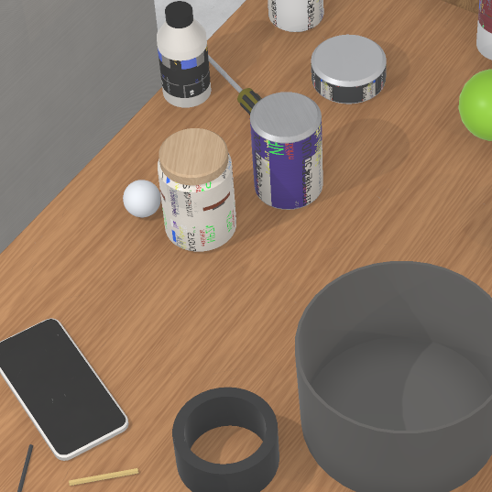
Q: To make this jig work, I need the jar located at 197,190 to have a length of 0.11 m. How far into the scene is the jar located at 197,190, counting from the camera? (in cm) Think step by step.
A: True size ≈ 13.0 cm
Endpoints: (190, 128), (204, 250)
Apparent size = √((204 - 190)² + (250 - 128)²) = 123 px
Focal length ≈ 1720 px
Distance from the camera = focal length × true size / apparent size = 1720 × 13.0 / 123 = 181.8 cm
